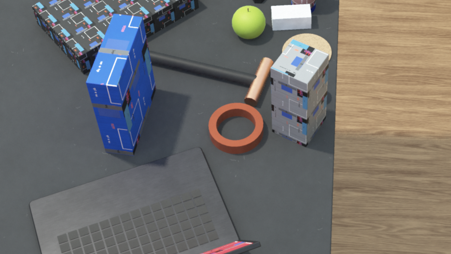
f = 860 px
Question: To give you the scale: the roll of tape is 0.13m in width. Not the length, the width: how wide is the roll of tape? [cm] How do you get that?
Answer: Physical size = 13.0 cm, as given
There's nothing to calculate: the width is 13.0 cm.
